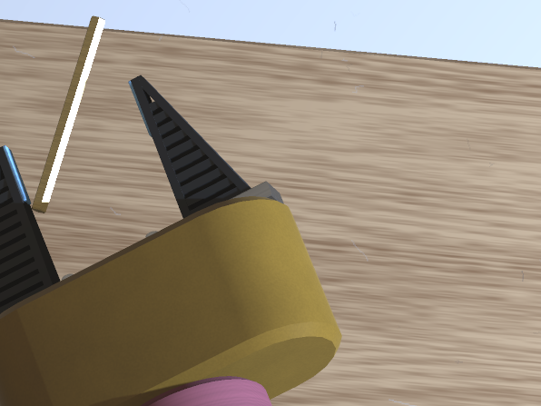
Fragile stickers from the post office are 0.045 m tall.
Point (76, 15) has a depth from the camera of 2.6 m.
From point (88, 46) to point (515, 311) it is 0.2 m.
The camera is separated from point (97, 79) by 1.8 m.
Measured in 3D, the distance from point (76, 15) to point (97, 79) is 0.8 m.
